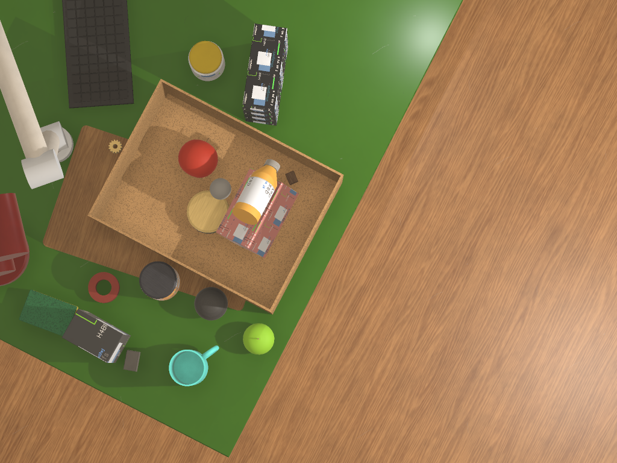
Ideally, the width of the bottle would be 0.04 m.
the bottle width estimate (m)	0.05
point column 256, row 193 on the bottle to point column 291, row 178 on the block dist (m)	0.16
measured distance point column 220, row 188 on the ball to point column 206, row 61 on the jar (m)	0.25
